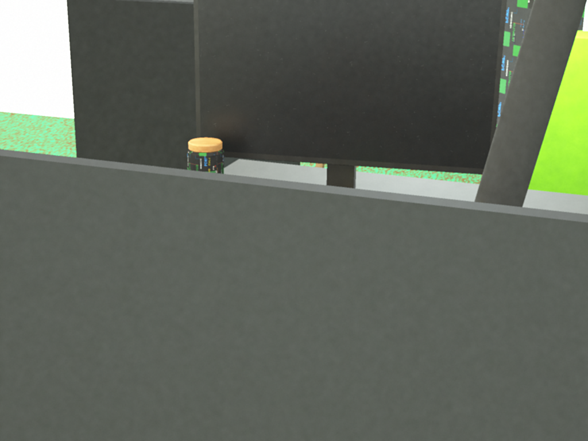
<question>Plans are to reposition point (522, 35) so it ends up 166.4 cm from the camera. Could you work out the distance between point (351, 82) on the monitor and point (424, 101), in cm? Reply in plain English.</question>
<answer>approx 14.3 cm</answer>
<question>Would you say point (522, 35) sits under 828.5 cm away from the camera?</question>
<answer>Yep.</answer>
